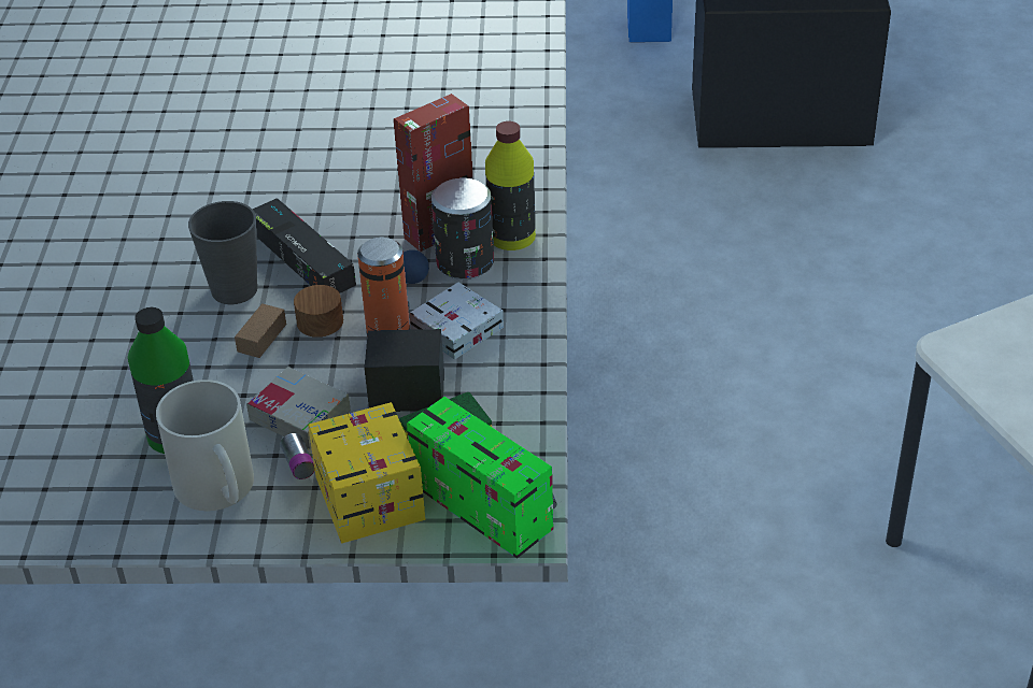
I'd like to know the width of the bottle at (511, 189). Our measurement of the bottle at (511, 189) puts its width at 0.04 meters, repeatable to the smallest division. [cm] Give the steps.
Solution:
Real span ≈ 4.0 cm (from the question)
No estimate is needed, so the answer is 4.0 cm.
